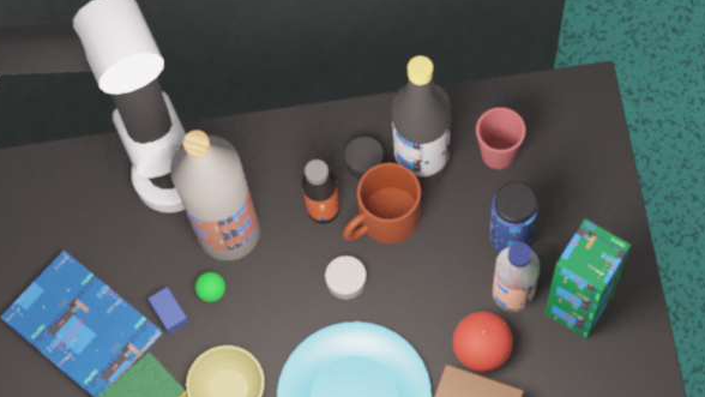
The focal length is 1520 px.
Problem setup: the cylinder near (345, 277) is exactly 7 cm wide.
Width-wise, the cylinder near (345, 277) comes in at 7 cm.
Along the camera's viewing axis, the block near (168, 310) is 275 cm out.
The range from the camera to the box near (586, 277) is 249 cm.
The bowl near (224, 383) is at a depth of 273 cm.
